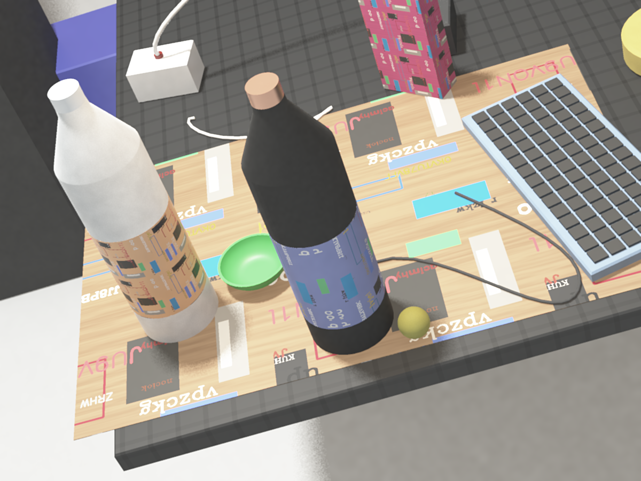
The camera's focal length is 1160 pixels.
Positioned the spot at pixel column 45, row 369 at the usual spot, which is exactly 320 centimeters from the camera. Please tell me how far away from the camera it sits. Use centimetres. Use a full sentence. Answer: Measured from the camera, the spot at pixel column 45, row 369 is 320 centimeters away.
